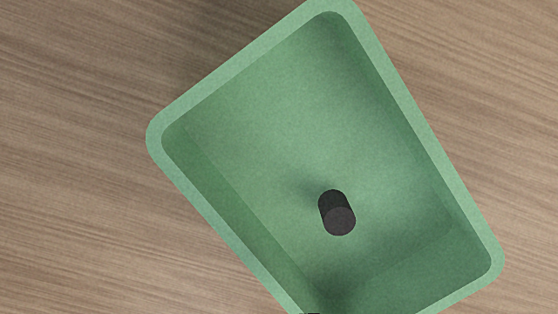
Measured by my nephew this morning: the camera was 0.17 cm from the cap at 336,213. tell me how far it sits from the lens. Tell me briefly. About 0.173m, going by the photo. Is 0.17 cm a typo?
